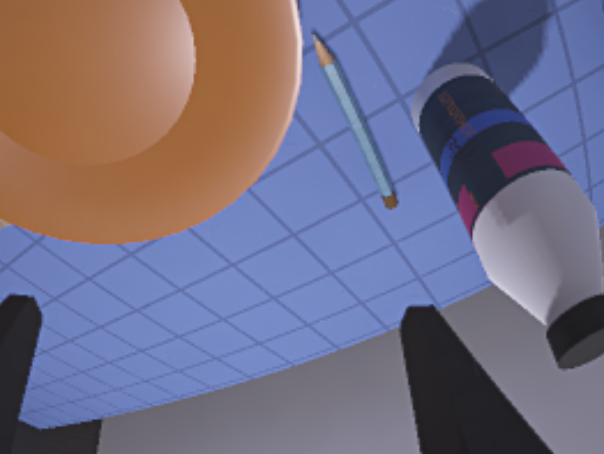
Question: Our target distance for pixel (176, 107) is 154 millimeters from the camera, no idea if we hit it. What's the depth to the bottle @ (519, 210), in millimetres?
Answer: 154 millimeters

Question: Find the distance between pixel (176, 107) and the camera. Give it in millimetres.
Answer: 224 millimeters

